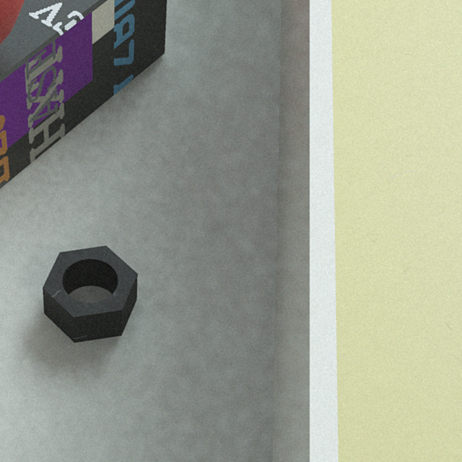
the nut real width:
0.9 in
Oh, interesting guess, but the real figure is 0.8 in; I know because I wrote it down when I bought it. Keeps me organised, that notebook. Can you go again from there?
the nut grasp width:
0.8 in
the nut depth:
12.1 in
